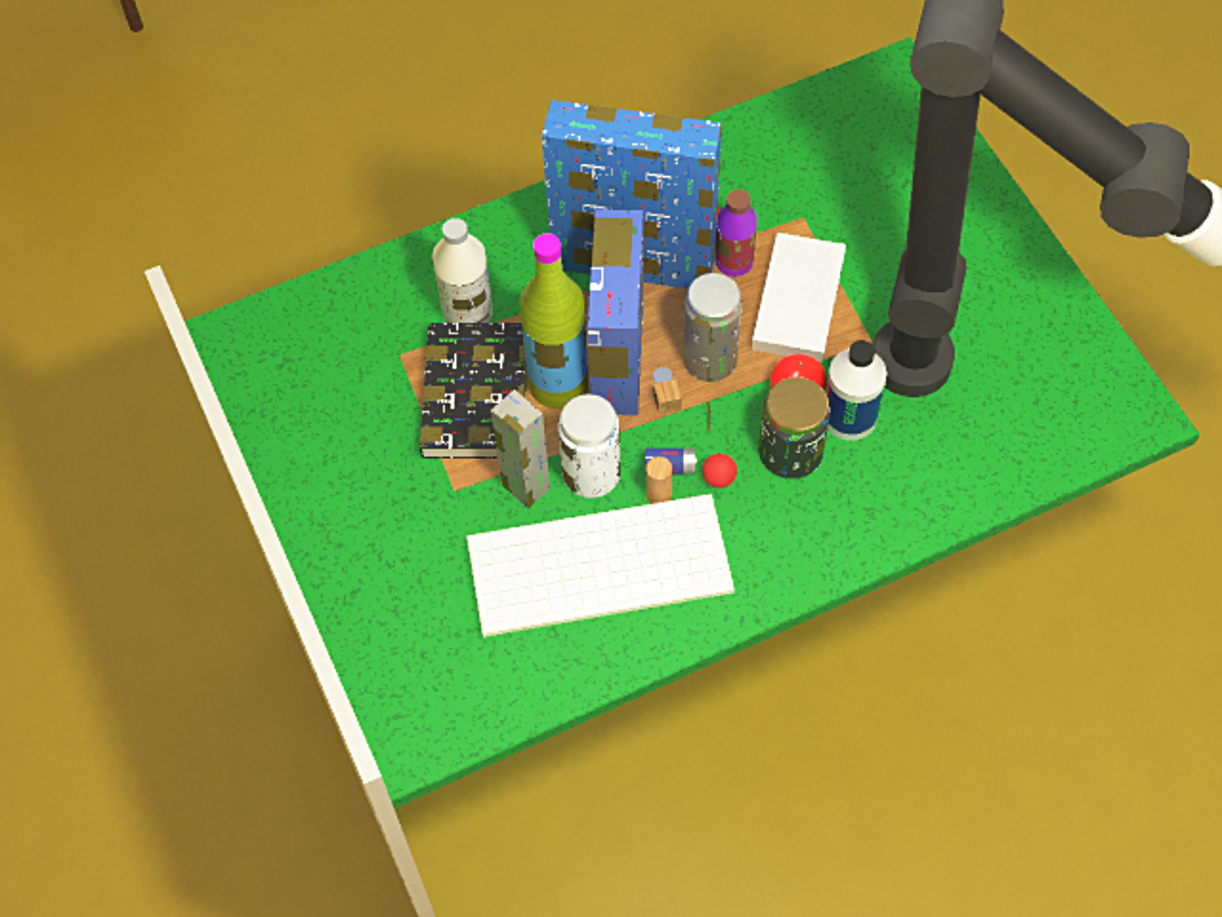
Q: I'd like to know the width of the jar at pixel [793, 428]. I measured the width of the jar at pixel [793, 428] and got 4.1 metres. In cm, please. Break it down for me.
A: 4.1 metres can't be right, so I'll go by the picture.
Distance ≈ 218.7 cm
Endpoints: (762, 422), (826, 433)
Size in the image = √((826 − 762)² + (433 − 422)²) = 65 px
Focal length ≈ 1850 px
Actual size = distance × size in the image / focal length = 218.7 × 65 / 1850 = 7.7 cm
